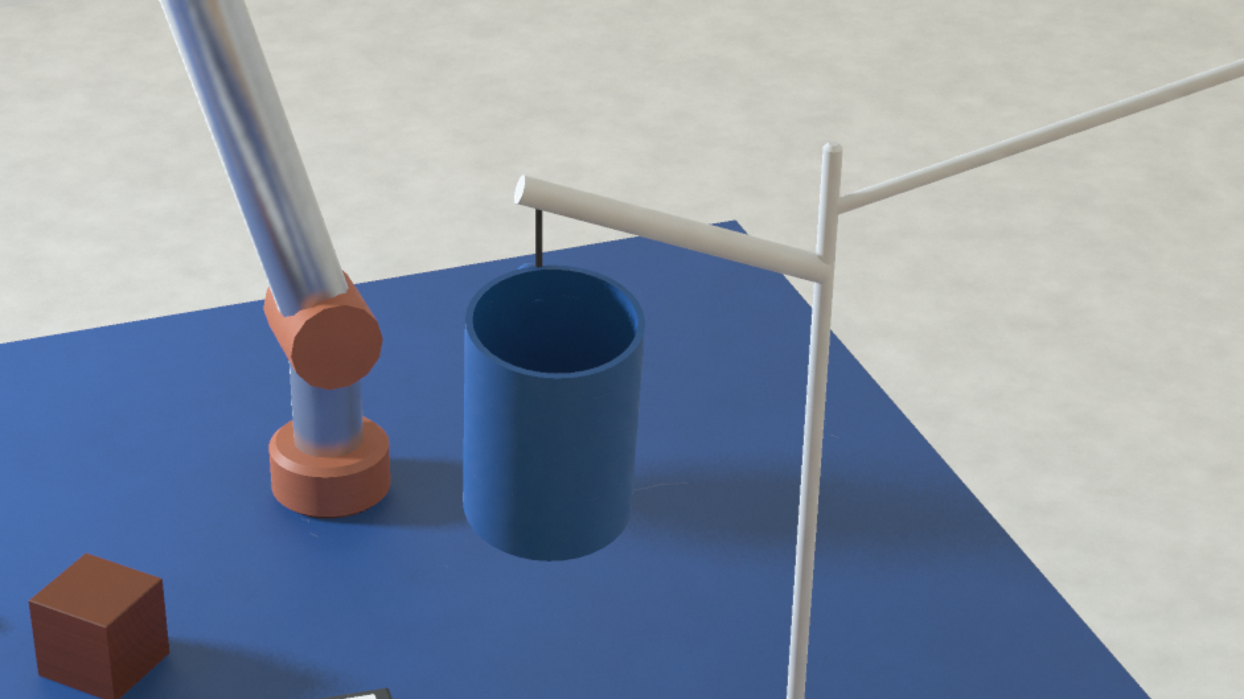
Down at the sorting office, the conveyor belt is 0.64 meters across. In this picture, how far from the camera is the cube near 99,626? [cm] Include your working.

True span ≈ 8.1 cm
Edge pixels: (29, 604), (169, 650)
Span in the image = sqrt((169 - 29)^2 + (650 - 604)^2) = 147 px
Focal length ≈ 2690 px
Distance = focal length * true span / span in the image = 2690 * 8.1 / 147 = 148.2 cm
